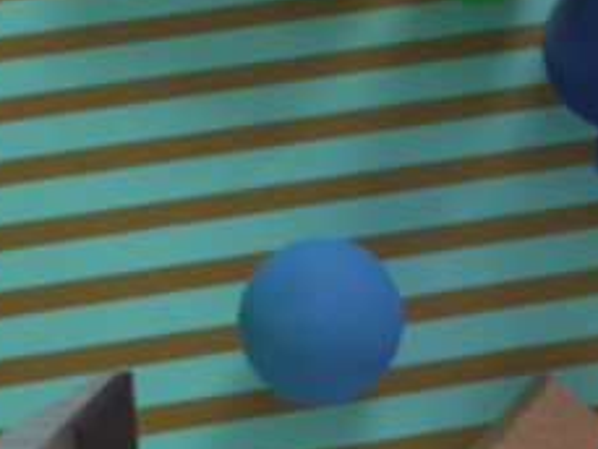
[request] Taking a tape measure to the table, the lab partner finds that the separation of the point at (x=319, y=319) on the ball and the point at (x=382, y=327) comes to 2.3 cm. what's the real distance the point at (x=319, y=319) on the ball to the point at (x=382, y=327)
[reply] 2.3 cm
